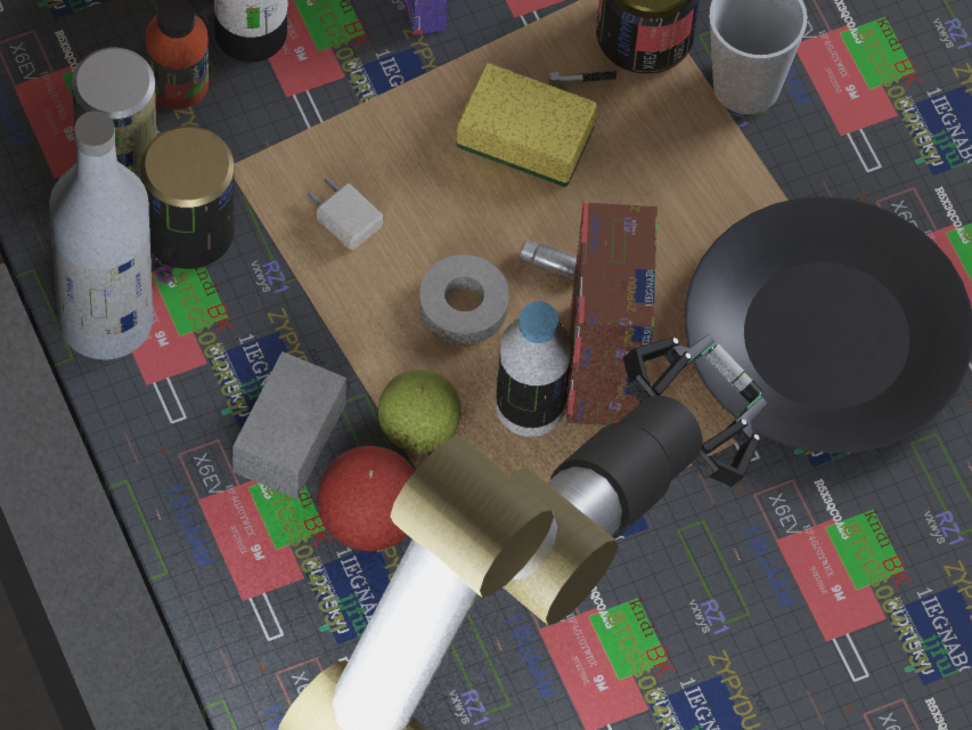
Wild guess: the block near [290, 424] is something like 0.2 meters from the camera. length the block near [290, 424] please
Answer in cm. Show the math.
Distance from the camera ~ 399.2 cm
Opposite edges: (260, 483), (318, 366)
Size in the image = sqrt((318 - 260)**2 + (483 - 366)**2) = 131 px
Focal length ~ 5080 px
Real size = distance from the camera * size in the image / focal length = 399.2 * 131 / 5080 = 10.3 cm
